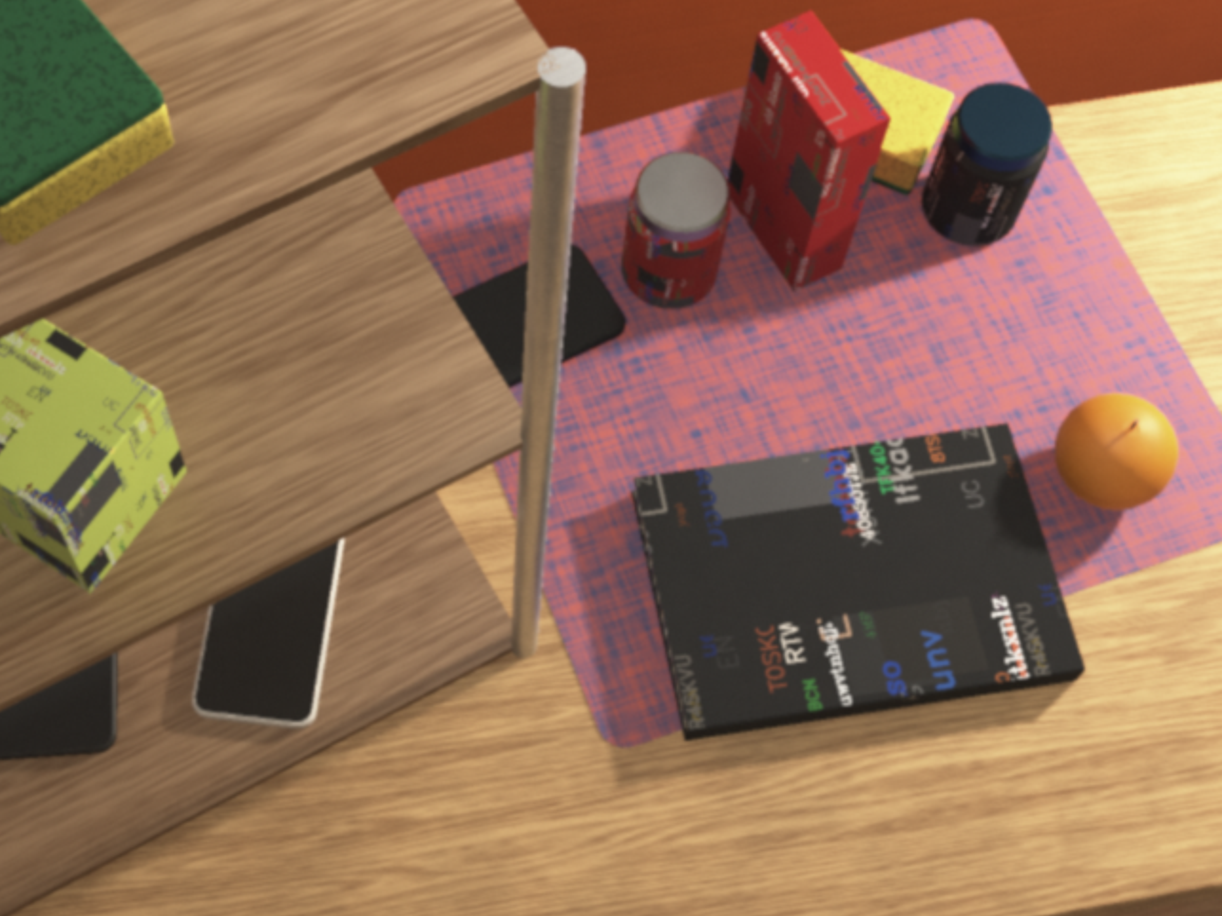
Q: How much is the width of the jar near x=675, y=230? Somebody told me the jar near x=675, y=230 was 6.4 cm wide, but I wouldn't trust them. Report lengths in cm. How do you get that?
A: Distance from the camera ~ 118.4 cm
Edges: (627, 222), (725, 238)
Size in pixels = sqrt((725 - 627)**2 + (238 - 222)**2) = 99 px
Focal length ~ 1980 px
Actual size = distance from the camera * size in pixels / focal length = 118.4 * 99 / 1980 = 5.9 cm
